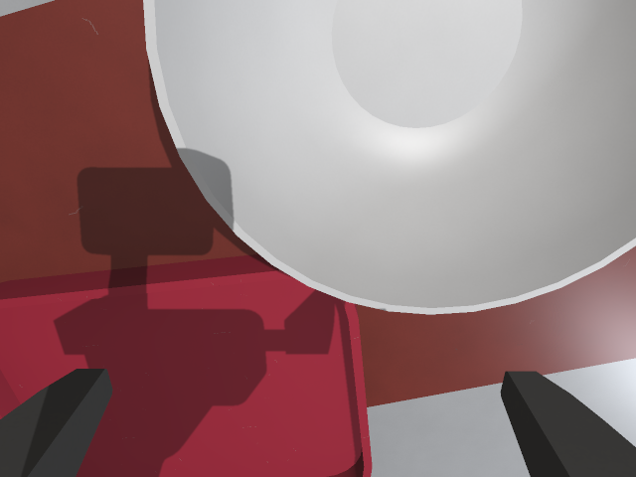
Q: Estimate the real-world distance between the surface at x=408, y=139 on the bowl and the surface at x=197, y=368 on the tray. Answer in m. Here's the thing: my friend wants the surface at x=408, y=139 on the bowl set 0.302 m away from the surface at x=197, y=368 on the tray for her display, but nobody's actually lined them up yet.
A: 0.174 m
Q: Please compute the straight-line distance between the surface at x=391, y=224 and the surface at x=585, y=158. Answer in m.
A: 0.08 m
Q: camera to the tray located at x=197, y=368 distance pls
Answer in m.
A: 0.273 m
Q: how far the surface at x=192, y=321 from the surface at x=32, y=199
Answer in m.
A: 0.099 m
